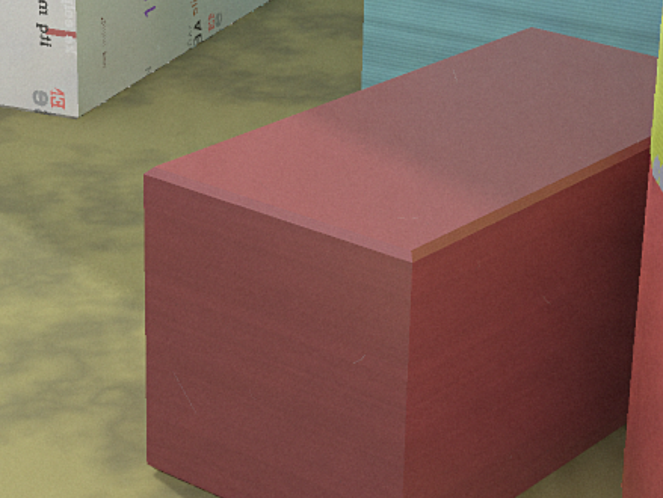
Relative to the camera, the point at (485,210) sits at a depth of 20.7 cm.
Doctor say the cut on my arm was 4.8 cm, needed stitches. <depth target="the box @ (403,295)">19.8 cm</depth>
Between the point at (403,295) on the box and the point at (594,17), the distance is 12.3 cm.
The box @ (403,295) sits 19.8 cm from the camera.
